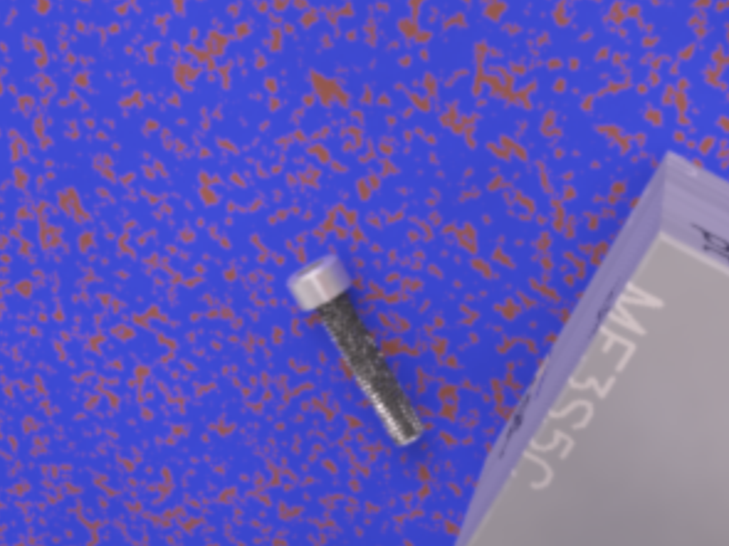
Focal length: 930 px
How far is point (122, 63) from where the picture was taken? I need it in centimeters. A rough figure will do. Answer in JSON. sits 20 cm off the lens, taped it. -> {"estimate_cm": 20}
